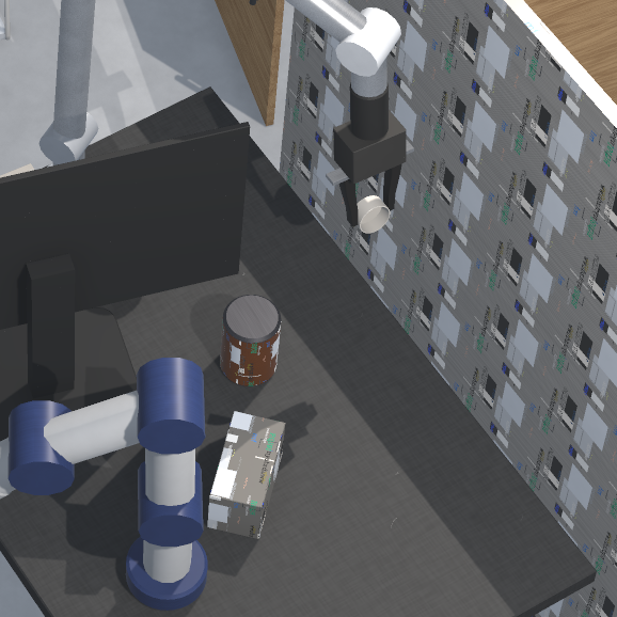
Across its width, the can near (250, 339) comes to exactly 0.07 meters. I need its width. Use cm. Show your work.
Actual span ≈ 7.0 cm (as stated)
There's nothing to calculate: the width is 7.0 cm.
